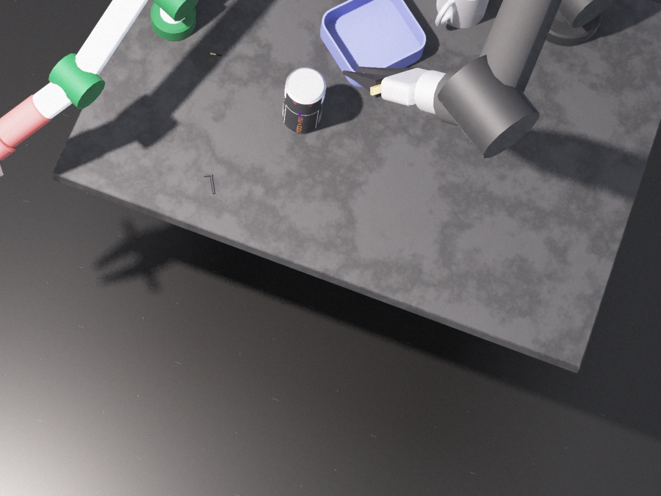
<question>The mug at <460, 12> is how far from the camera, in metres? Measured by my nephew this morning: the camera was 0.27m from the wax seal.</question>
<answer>3.11m</answer>
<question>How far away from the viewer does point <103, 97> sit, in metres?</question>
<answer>3.07m</answer>
